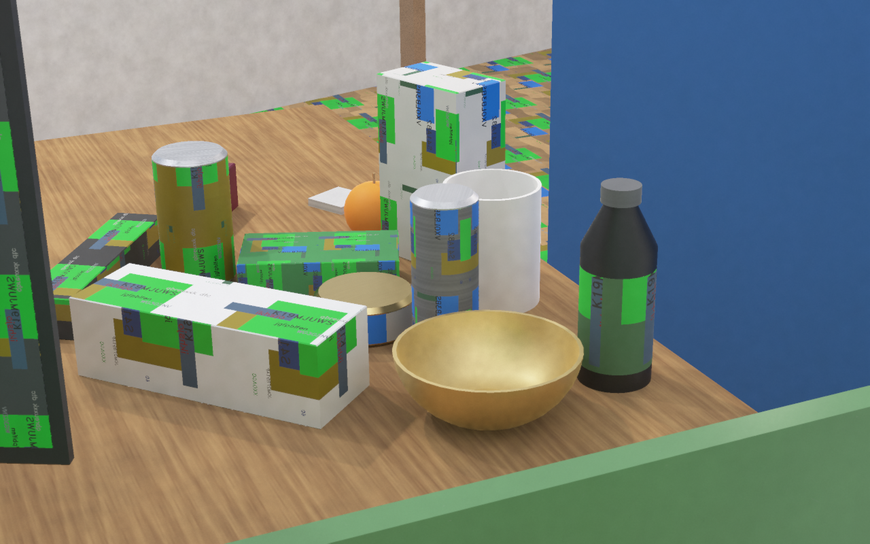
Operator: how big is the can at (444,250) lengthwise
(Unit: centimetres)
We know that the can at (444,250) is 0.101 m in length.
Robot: Based on your figure, 10.1 centimeters.
